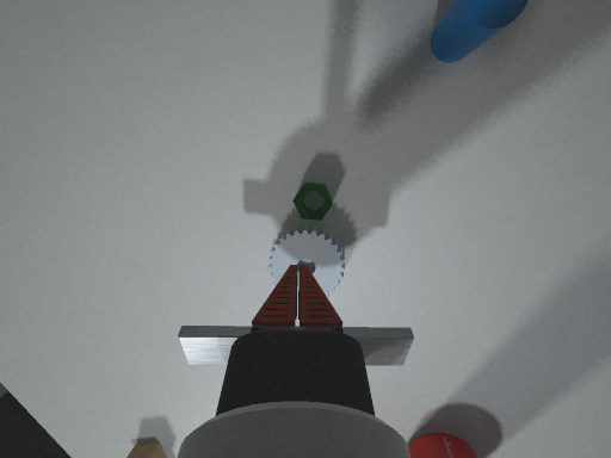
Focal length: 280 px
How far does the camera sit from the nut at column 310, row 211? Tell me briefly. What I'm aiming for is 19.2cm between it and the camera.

Roughly 21cm from the viewpoint.

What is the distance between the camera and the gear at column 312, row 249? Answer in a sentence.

It's 21.2cm away.

